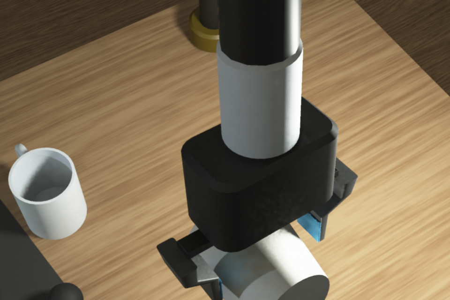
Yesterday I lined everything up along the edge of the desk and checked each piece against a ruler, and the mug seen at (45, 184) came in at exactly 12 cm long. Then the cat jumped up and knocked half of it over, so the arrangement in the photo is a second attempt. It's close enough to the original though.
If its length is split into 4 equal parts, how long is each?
3 cm.
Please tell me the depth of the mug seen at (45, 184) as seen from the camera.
93 cm.
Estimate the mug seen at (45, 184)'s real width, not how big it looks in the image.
7.6 cm.
